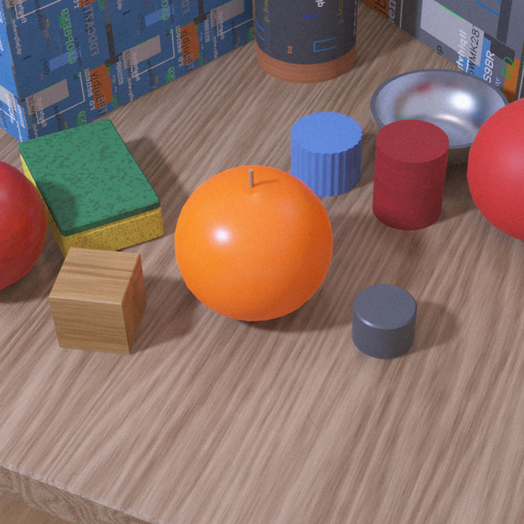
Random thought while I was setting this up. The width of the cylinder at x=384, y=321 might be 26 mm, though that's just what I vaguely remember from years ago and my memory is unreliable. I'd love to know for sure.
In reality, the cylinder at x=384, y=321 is 31 mm wide.
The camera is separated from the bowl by 689 mm.
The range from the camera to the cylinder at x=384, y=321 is 531 mm.
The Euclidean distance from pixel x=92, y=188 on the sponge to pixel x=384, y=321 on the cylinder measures 185 mm.
